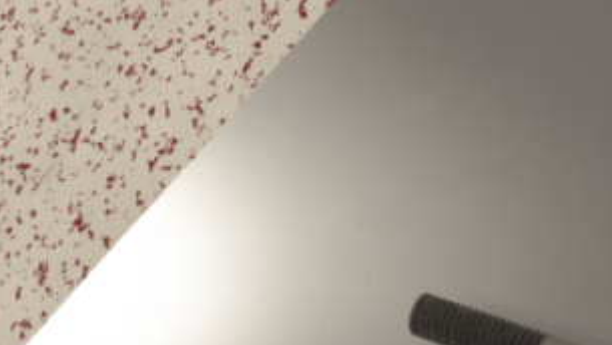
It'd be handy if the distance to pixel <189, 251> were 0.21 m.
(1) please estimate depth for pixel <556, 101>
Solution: 0.23 m
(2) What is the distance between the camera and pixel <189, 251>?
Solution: 0.28 m
